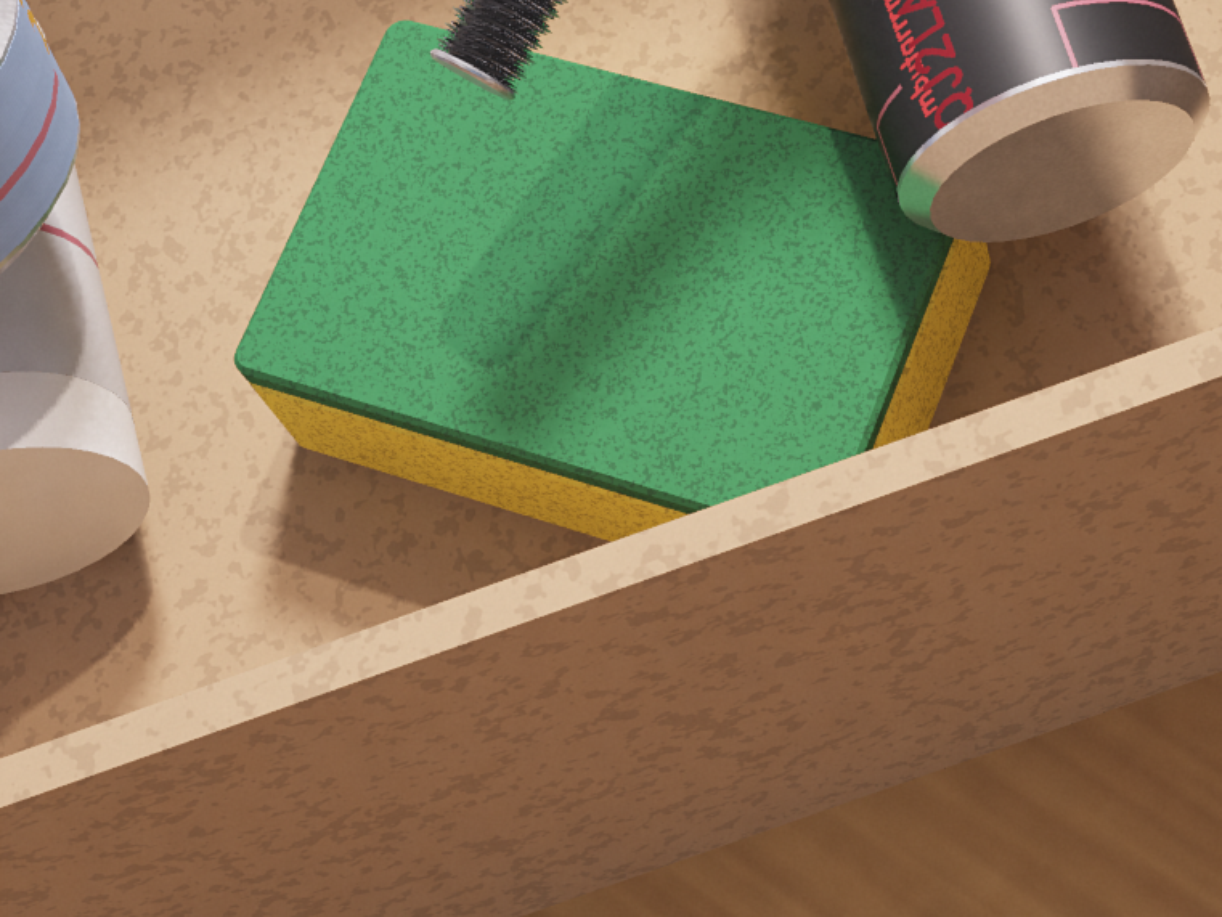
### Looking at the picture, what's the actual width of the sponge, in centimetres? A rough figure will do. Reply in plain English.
The width across the sponge works out to 8 centimeters.

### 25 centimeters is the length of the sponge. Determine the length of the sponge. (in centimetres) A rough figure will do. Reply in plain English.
The overall length of the sponge works out to 25 centimeters.

